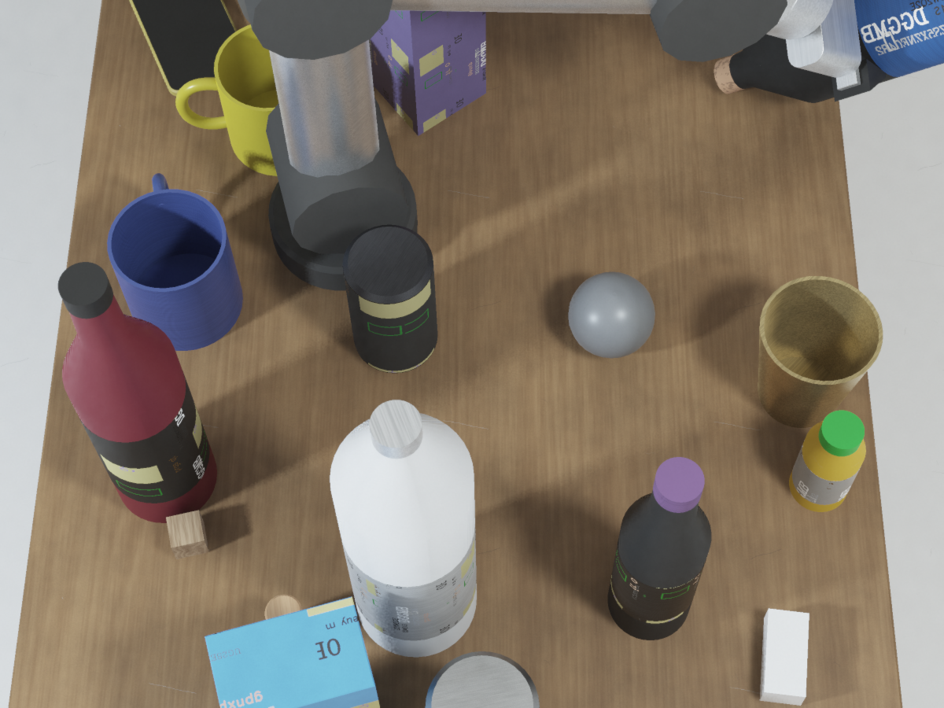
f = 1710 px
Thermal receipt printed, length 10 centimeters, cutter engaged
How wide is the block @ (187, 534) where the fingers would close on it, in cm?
Roughly 2.6 centimetres.

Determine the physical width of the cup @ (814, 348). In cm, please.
That'd be about 11.5 centimetres.

